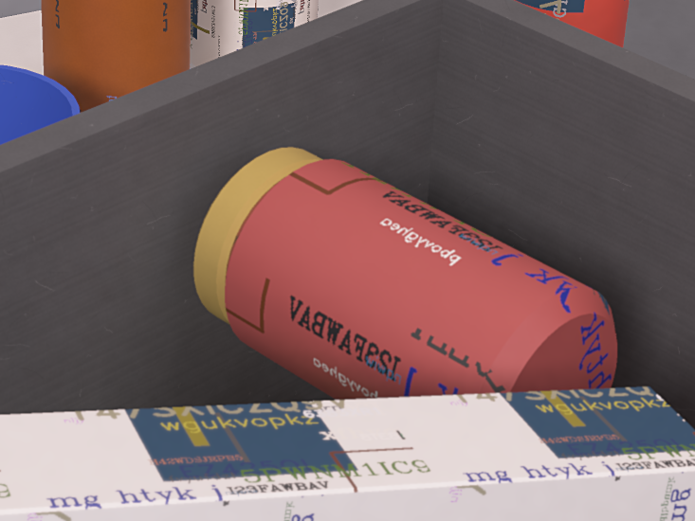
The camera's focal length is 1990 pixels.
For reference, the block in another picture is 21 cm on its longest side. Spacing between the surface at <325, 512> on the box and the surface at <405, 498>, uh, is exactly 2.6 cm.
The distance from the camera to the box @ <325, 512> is 60.6 cm.
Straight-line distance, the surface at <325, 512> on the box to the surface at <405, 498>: 2.6 cm.
